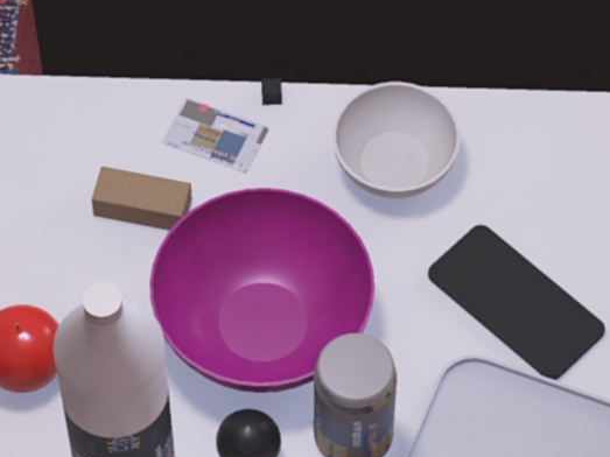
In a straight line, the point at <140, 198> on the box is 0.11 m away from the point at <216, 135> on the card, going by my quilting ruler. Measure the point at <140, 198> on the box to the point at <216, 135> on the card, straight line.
0.11 m

